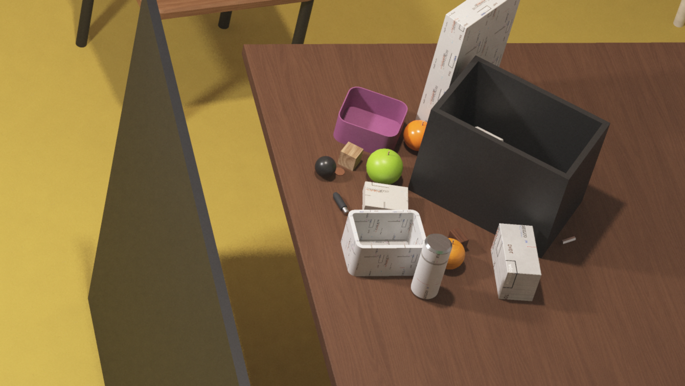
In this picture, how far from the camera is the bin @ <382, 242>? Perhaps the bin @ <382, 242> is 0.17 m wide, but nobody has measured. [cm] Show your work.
True span: about 15.7 cm
Opposite edges: (341, 242), (423, 242)
Apparent span = 423 - 341 = 82 px
Focal length: about 2610 px
Distance from the camera = focal length * true span / apparent span = 2610 * 15.7 / 82 = 499.7 cm
